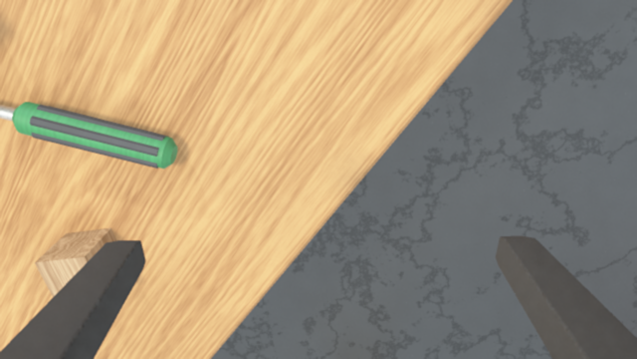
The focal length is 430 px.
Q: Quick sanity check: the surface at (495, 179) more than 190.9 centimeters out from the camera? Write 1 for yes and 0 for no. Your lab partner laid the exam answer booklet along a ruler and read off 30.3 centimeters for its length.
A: 0
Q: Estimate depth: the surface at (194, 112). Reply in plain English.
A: I'd estimate 19.7 centimeters.
